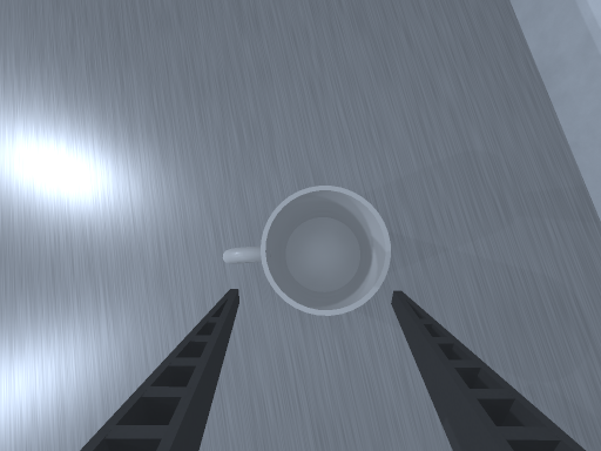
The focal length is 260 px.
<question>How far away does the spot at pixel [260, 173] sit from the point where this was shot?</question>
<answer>Its depth is about 259 mm.</answer>
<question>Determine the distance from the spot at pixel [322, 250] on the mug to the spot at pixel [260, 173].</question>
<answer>About 100 mm apart.</answer>
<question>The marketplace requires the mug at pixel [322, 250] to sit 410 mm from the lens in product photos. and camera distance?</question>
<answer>That's 239 mm.</answer>
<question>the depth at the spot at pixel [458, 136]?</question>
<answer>Roughly 250 mm from the viewpoint.</answer>
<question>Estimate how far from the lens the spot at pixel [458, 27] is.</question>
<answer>Its depth is about 267 mm.</answer>
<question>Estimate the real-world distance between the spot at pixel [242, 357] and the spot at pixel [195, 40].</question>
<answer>Just about 341 mm.</answer>
